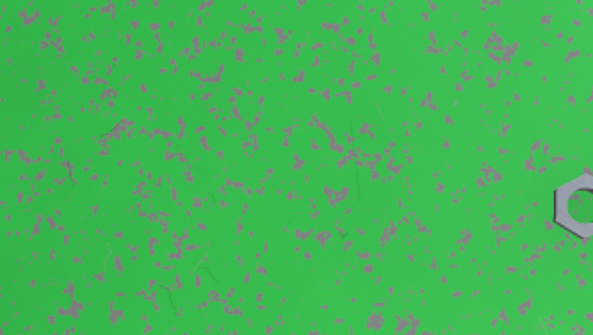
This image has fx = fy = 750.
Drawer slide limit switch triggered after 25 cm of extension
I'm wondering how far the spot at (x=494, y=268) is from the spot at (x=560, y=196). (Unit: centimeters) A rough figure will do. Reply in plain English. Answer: About 3 cm, straight-line.
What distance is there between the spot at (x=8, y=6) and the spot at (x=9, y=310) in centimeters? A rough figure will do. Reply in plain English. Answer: ~10 cm
